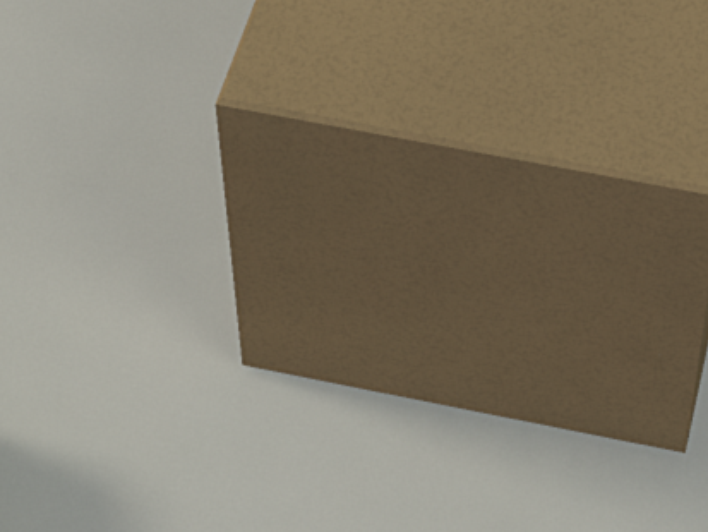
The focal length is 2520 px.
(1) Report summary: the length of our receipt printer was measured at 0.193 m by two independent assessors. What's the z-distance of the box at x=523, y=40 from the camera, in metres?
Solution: 0.374 m from the camera.
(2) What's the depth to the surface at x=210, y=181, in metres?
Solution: That's 0.446 m.
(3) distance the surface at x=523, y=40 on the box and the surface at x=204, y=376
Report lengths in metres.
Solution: roughly 0.086 m
